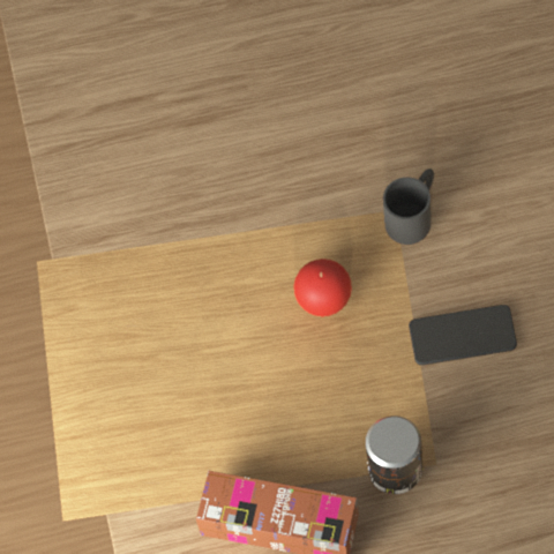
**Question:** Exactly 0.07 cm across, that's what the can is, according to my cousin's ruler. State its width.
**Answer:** Roughly 0.07 m. The 0.07 cm figure must have the wrong number or unit.

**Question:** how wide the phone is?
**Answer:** about 0.07 m

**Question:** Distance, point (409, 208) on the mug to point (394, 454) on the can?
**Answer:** about 0.43 m

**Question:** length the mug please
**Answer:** about 0.1 m

